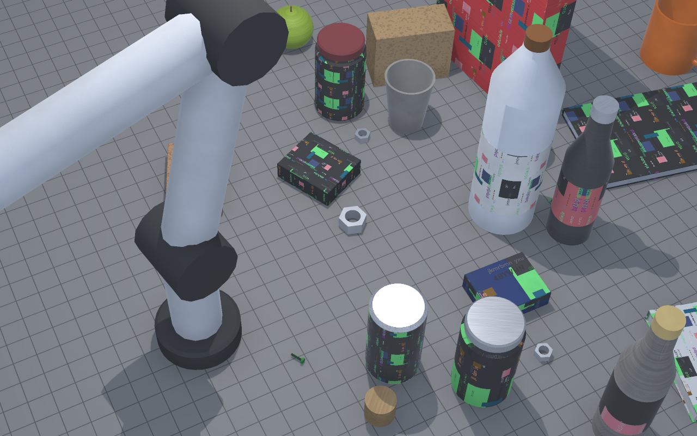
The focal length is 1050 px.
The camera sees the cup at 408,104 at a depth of 1.44 m.
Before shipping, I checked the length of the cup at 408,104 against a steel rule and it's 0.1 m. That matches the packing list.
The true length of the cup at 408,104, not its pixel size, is 0.1 m.
